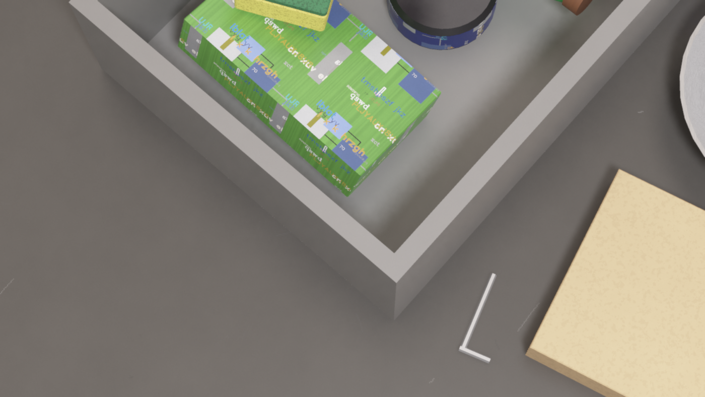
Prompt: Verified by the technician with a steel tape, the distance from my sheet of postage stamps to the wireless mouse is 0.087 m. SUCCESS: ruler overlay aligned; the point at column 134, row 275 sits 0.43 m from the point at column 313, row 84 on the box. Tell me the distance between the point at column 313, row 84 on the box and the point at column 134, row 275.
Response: Straight line: 0.43 m.

